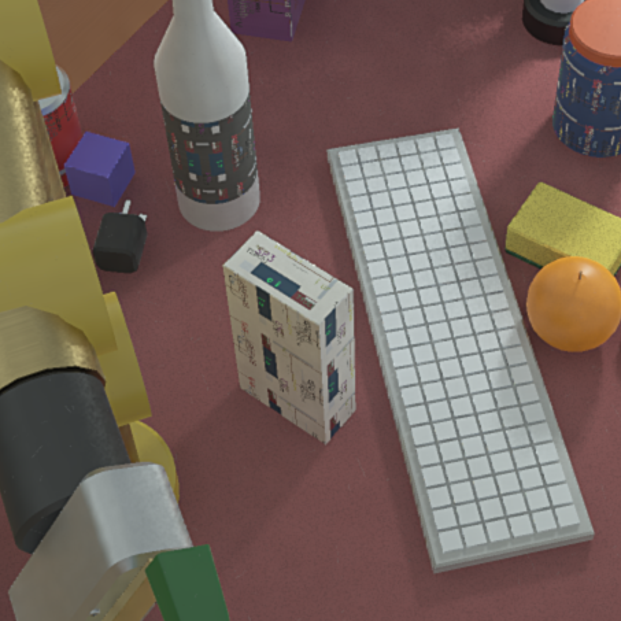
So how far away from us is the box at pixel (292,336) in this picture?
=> About 108.4 cm
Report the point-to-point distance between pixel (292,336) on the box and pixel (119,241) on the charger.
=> About 25.5 cm
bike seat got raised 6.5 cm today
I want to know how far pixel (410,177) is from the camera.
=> About 132.4 cm
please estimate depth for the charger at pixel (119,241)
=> About 127 cm
